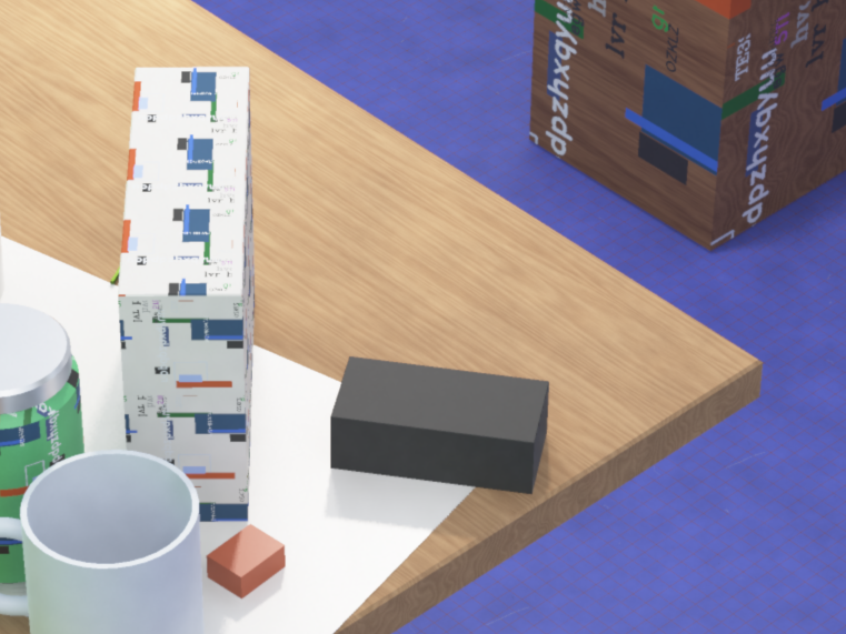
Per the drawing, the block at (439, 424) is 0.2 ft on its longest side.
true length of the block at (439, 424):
0.2 ft.
